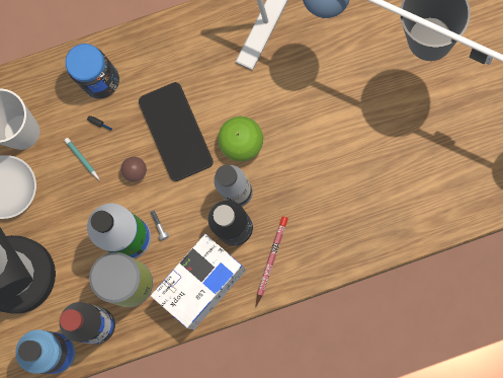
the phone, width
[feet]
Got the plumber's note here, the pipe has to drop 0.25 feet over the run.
0.2
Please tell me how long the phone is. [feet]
0.5
